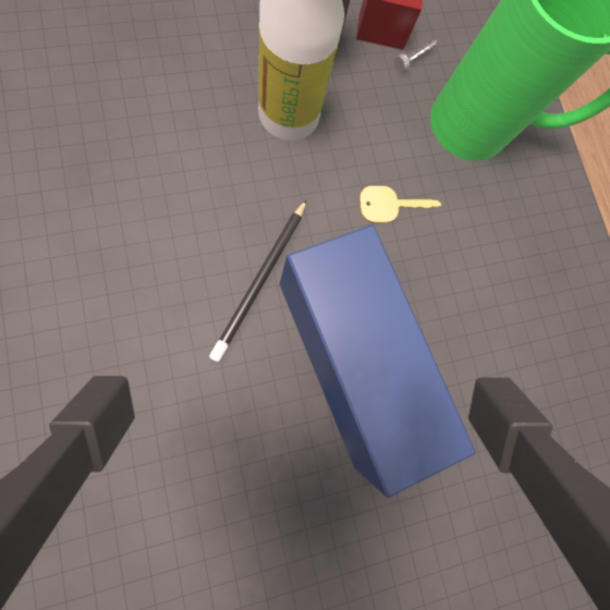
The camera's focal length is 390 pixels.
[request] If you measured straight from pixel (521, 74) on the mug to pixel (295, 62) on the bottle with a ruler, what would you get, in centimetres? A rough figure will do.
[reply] 13
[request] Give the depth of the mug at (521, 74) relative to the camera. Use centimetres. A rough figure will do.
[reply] 22
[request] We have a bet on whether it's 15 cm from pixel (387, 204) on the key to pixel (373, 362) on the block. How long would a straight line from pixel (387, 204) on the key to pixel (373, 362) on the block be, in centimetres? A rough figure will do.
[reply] 14
